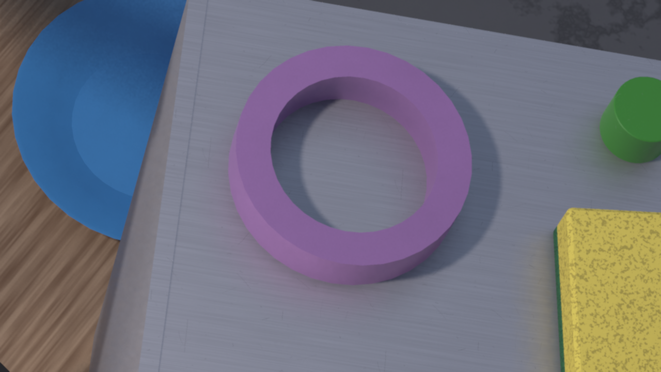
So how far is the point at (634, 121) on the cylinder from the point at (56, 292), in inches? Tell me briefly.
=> Straight line: 21.8 inches.
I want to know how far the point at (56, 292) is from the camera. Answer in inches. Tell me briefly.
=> Depth: 64.4 inches.
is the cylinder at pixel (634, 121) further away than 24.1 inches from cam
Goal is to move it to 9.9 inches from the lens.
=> Yes
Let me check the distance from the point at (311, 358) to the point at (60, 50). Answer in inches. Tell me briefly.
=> Looks like 23.3 inches.
